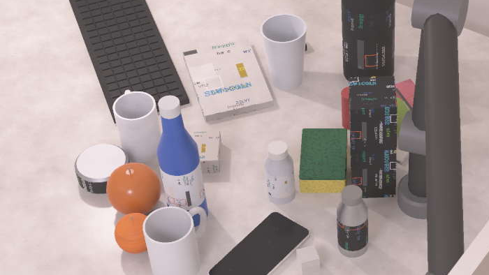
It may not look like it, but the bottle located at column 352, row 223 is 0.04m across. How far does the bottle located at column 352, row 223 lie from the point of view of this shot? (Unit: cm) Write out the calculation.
Actual span = 4.0 cm (given)
Edge pixels: (337, 221), (367, 221)
Span in pixels = 367 - 337 = 30 px
Focal length ≈ 1160 px
Distance from the camera = focal length × actual span / span in pixels = 1160 × 4.0 / 30 = 154.7 cm
